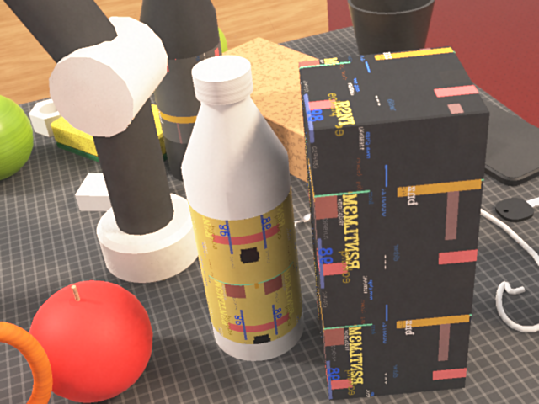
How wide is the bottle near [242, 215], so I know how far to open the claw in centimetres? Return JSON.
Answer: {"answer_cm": 5.7}
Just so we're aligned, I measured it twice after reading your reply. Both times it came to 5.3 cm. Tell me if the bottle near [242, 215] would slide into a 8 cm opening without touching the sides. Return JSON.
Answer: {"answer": true}
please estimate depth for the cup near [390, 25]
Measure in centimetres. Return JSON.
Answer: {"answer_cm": 64.7}
